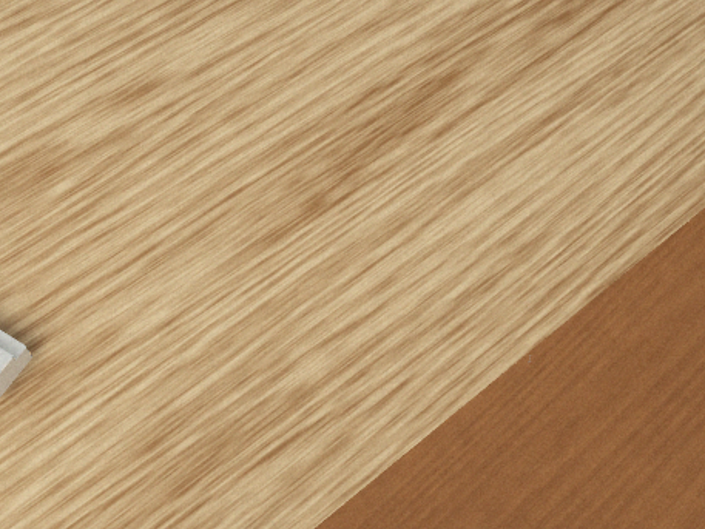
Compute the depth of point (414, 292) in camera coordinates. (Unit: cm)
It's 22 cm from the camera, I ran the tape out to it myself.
22 centimetres.
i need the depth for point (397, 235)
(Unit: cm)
22.5 centimetres.
